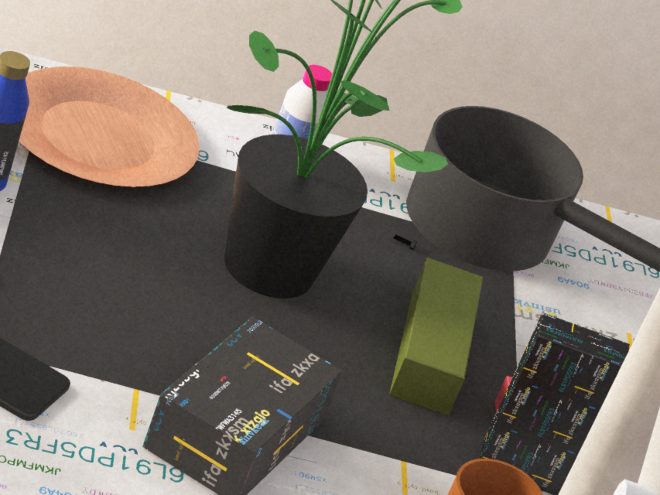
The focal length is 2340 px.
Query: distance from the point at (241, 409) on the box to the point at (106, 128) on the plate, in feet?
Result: 1.7 feet
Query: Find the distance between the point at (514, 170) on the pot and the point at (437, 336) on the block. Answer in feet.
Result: 1.3 feet
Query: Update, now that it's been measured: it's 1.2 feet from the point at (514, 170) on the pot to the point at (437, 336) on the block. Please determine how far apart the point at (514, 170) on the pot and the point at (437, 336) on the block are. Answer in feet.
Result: 1.2 feet
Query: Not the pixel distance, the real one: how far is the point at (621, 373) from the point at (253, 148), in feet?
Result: 1.8 feet
